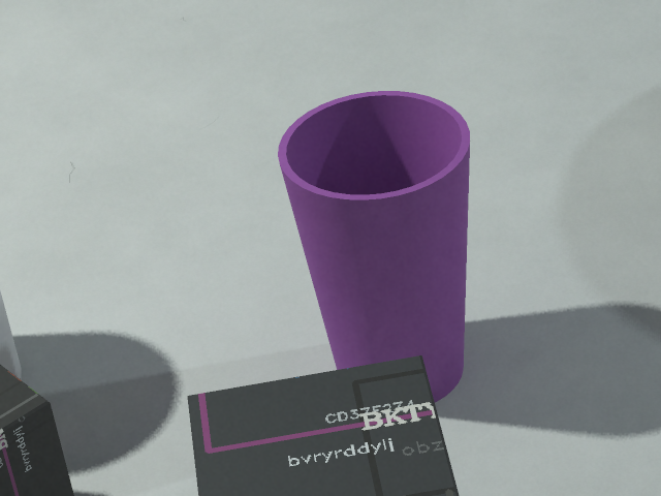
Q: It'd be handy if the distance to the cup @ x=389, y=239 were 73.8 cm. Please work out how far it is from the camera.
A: 70.1 cm
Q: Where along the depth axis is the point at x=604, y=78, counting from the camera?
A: 92.6 cm
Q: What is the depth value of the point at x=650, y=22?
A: 96 cm
